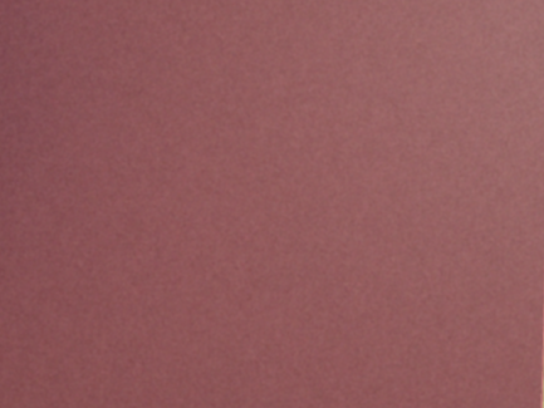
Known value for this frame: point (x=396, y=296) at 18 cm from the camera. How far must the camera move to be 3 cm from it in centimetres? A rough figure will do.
15
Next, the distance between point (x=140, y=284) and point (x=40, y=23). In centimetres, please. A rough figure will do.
7
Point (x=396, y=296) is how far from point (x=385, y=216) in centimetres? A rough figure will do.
2
